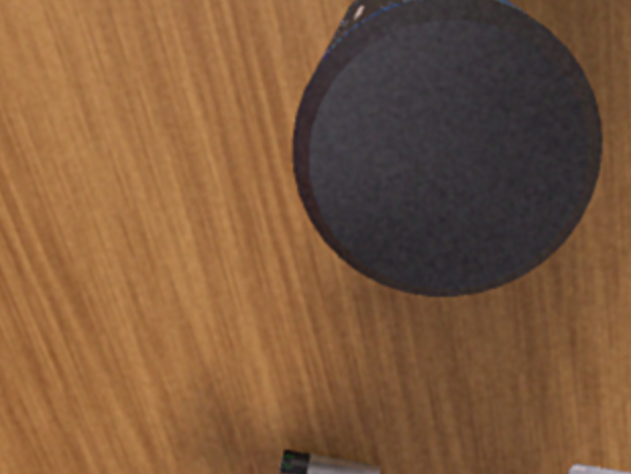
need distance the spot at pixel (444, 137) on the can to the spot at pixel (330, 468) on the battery Straight line: 215 millimeters.
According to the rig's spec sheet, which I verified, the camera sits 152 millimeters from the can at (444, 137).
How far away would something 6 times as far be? Going by the figure you gave, it's 912 millimeters.
